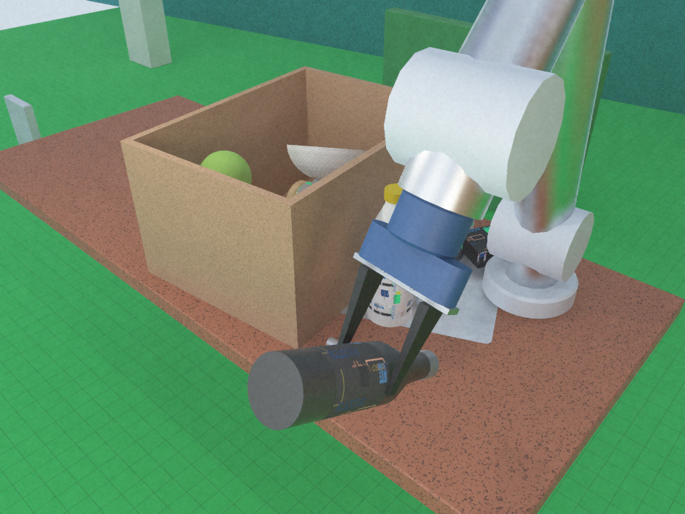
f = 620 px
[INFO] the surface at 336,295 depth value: 0.856 metres.
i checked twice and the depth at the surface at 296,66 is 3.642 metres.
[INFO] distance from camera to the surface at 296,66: 3.642 metres.
